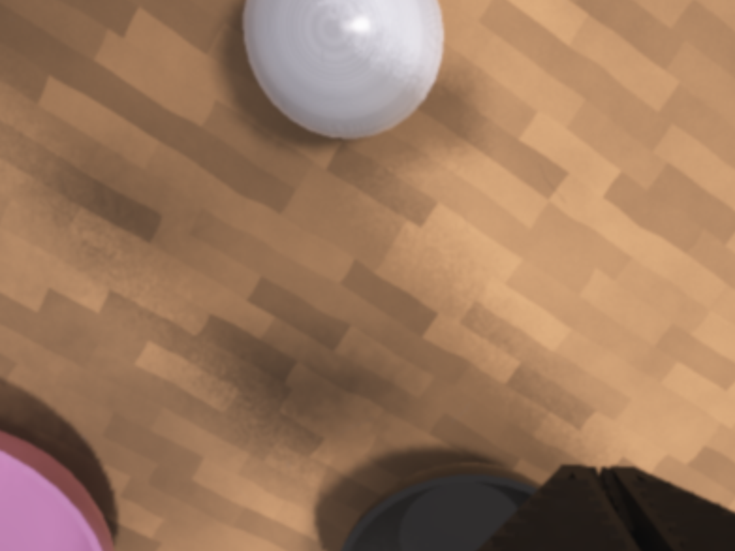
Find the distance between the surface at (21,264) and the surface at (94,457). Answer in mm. 81mm
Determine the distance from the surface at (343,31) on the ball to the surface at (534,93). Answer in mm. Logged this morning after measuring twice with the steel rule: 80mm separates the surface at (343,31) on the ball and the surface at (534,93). 80mm
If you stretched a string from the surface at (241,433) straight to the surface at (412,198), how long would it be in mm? 112mm
